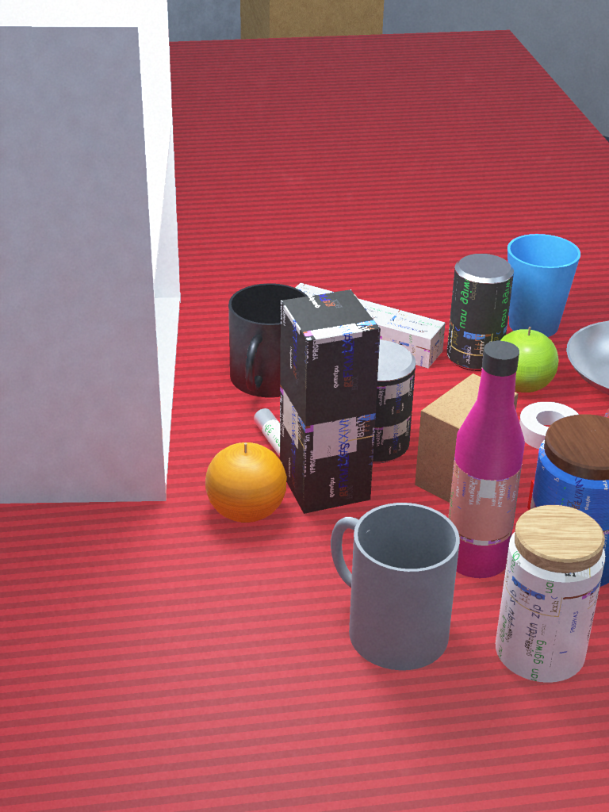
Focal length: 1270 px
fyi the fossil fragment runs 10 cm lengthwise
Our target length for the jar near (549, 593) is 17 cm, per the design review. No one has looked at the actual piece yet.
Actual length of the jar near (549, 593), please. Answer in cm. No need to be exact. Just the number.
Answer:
15
